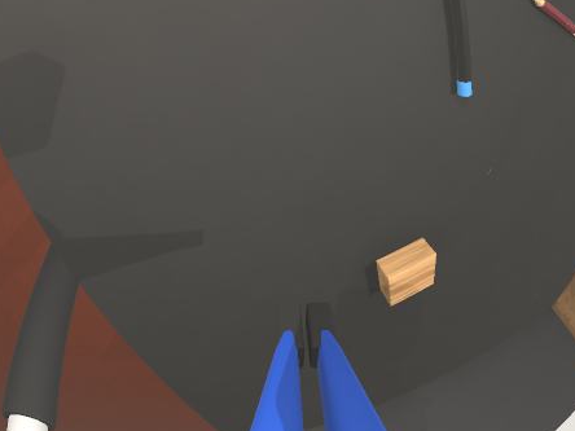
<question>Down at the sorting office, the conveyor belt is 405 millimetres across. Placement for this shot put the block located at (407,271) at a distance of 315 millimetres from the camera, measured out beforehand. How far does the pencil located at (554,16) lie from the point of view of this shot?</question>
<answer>190 millimetres</answer>
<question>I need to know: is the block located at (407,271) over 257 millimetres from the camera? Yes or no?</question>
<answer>Yes</answer>
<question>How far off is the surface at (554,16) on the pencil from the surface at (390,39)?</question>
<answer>224 millimetres</answer>
